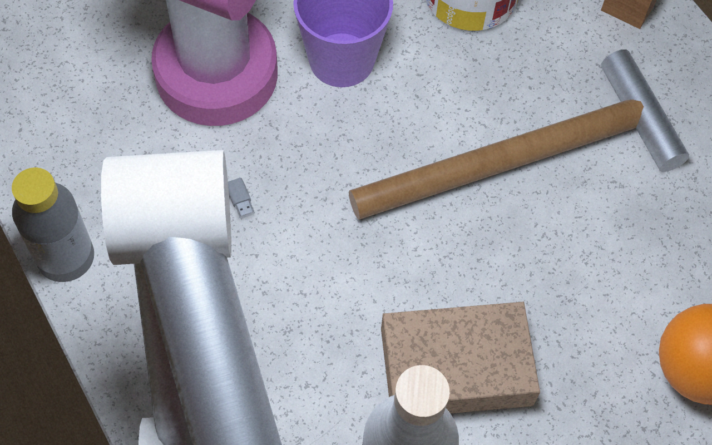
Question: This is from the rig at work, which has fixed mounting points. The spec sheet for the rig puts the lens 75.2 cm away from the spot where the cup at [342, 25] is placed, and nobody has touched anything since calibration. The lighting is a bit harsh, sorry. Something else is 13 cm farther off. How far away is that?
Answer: 88.2 cm

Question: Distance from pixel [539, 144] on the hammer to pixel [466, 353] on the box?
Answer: 14.6 cm

